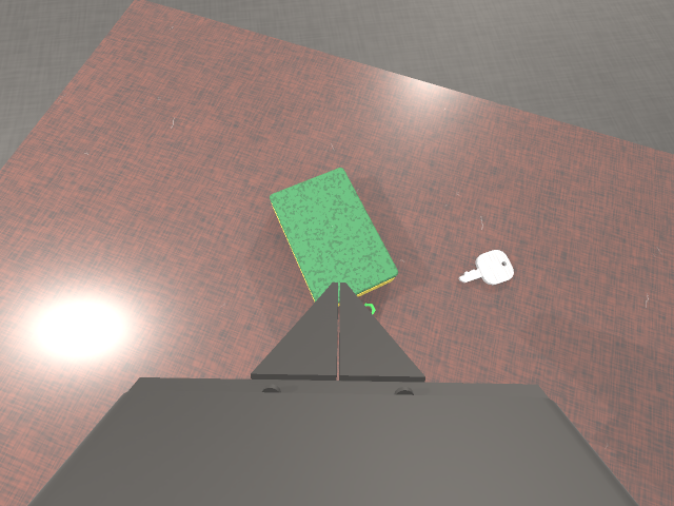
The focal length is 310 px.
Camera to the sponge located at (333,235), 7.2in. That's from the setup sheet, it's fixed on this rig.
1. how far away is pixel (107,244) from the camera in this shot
It's 7.8in away.
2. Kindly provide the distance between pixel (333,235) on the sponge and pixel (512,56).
I get 8.8in.
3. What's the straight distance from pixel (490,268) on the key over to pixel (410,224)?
I get 2.3in.
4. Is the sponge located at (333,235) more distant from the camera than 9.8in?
no
